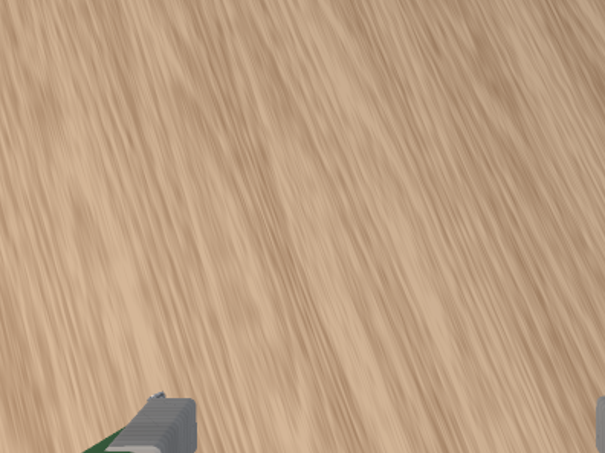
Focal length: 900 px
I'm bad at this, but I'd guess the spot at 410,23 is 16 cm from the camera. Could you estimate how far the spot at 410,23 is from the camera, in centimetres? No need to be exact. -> Roughly 31 cm.
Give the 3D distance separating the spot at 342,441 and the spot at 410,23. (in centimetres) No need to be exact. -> My estimate is 15 cm.
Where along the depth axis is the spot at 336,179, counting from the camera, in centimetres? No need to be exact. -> Approximately 28 cm.
